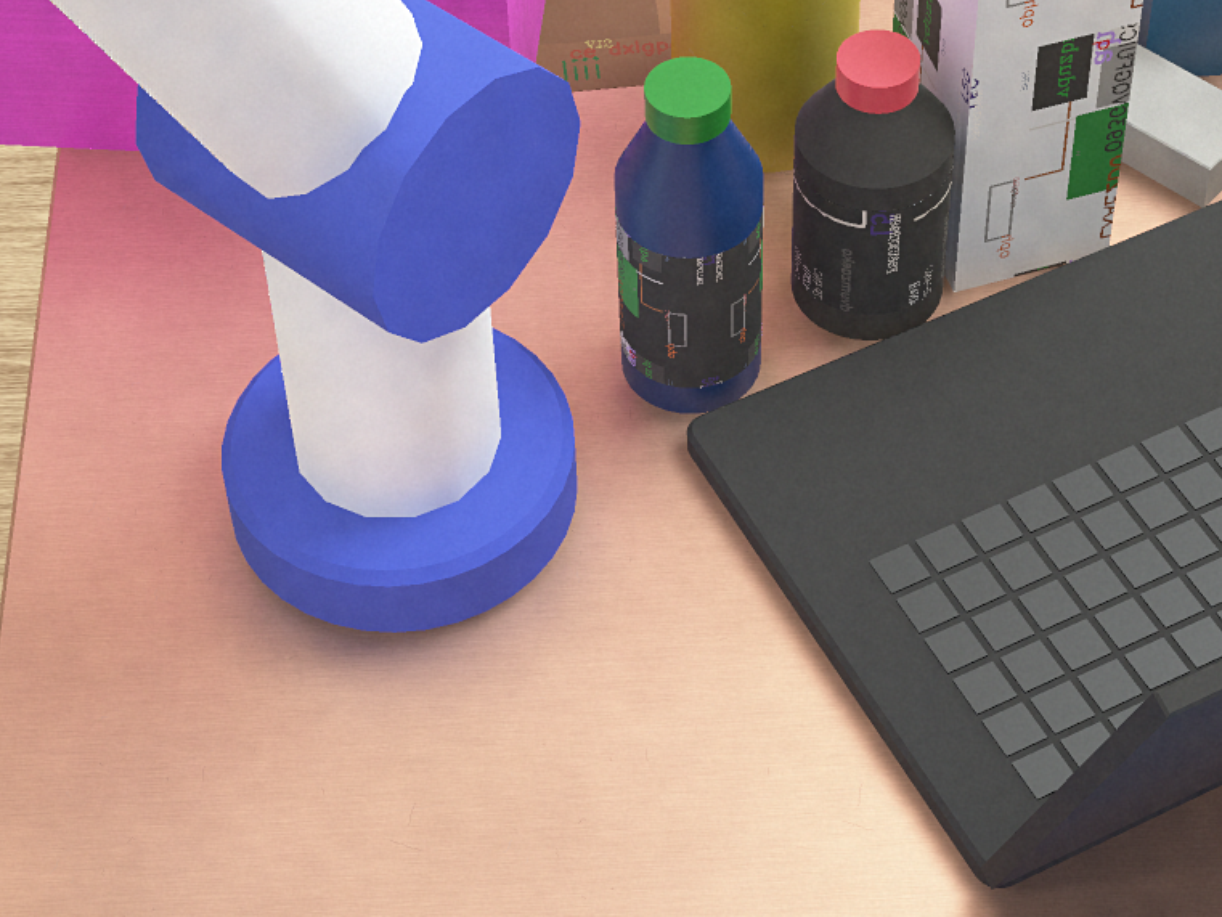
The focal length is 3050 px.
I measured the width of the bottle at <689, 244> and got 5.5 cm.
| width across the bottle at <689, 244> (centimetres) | 5.5 |
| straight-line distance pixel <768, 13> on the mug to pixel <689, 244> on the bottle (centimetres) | 13.8 |
